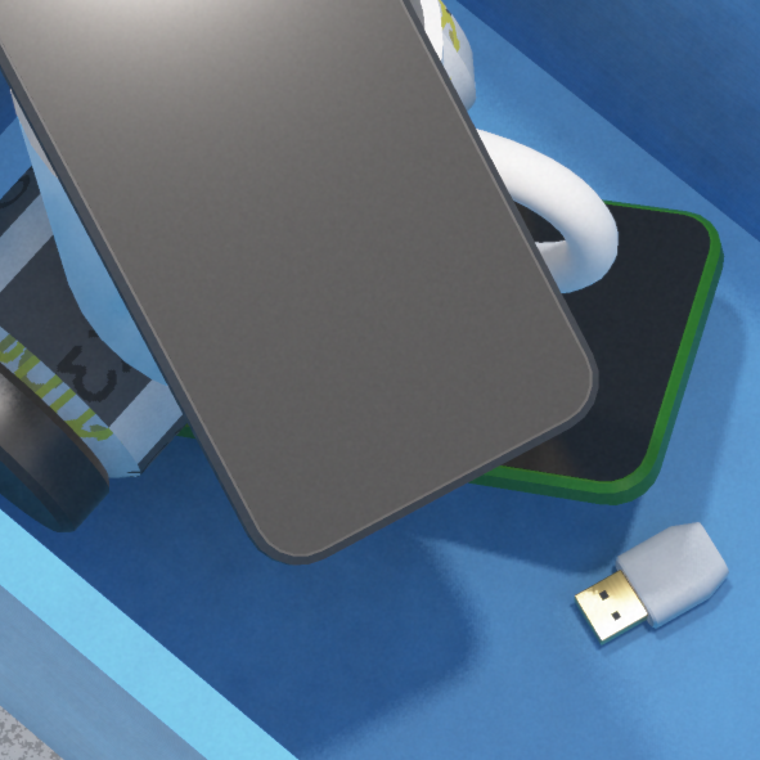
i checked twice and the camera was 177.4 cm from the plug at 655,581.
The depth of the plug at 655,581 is 177.4 cm.
